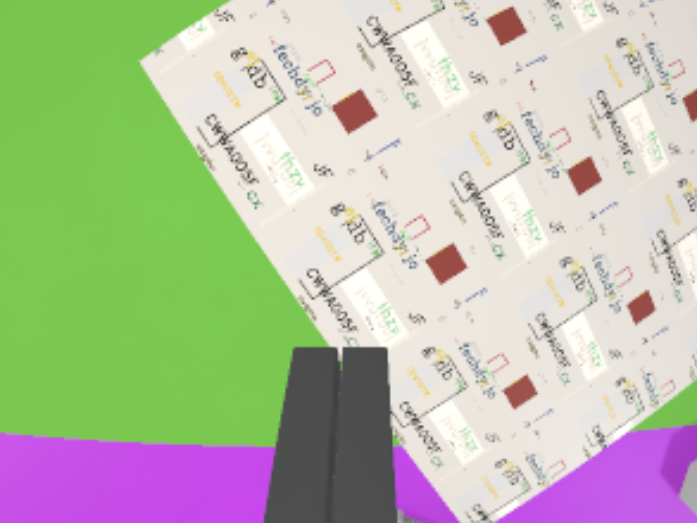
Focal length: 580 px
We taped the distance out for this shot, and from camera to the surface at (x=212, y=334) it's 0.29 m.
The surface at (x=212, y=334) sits 0.29 m from the camera.
